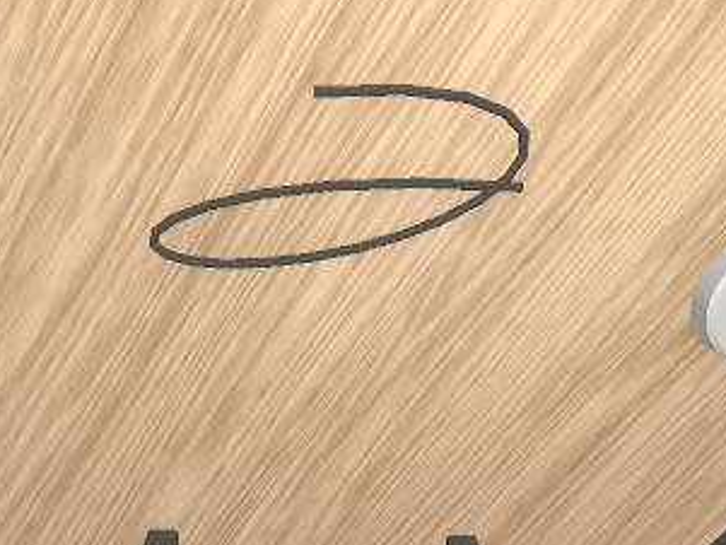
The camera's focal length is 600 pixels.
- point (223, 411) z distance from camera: 416 mm
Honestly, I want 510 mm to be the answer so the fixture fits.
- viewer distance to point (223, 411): 416 mm
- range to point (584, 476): 469 mm
